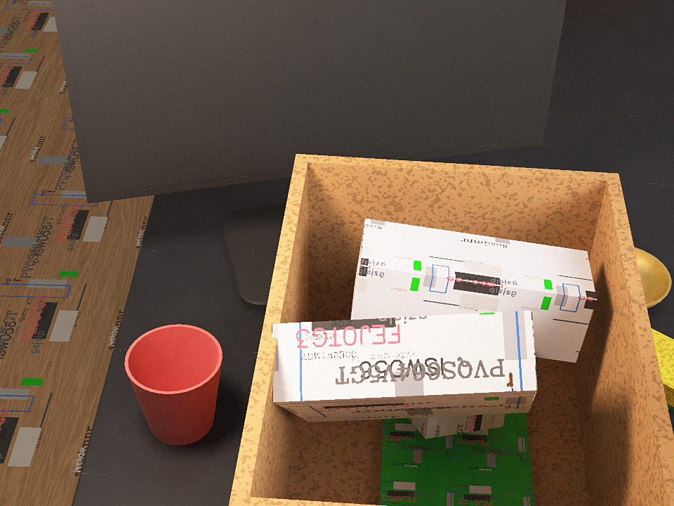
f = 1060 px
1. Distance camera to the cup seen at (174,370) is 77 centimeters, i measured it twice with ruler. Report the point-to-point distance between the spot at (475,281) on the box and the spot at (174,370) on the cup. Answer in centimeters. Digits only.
24
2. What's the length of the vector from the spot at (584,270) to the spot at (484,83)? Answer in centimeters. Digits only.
21.6
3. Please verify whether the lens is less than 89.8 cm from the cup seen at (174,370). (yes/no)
yes
